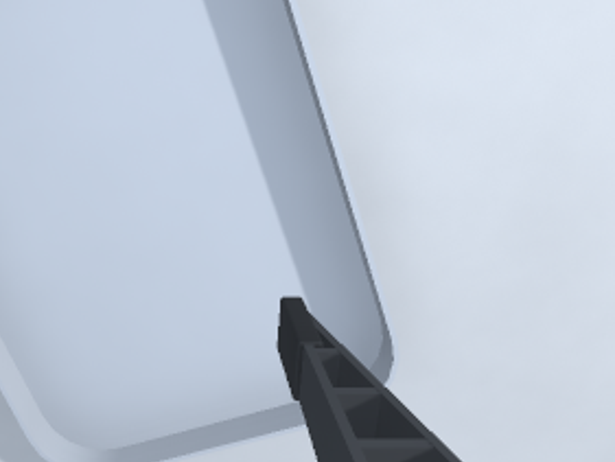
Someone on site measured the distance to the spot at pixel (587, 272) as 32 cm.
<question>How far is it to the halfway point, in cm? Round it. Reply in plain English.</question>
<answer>It works out to 16 cm.</answer>
